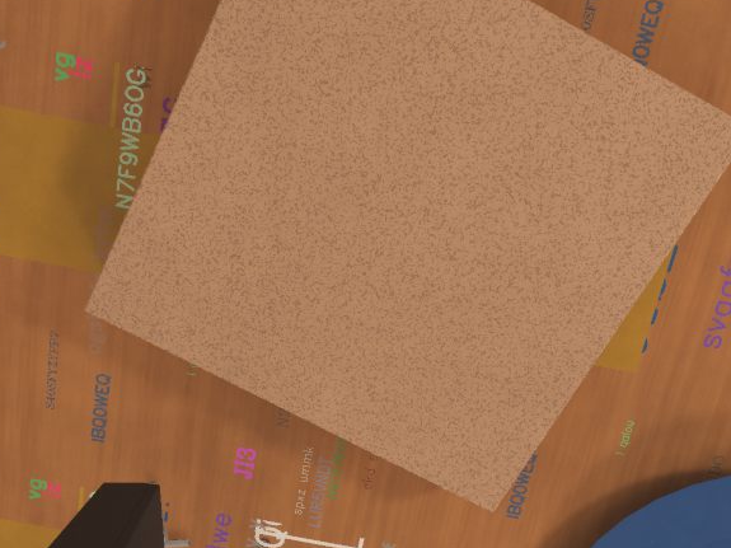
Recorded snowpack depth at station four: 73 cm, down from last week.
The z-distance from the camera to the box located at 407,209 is 30.1 cm.
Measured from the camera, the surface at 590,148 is 29.1 cm away.
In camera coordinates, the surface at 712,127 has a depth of 28.7 cm.
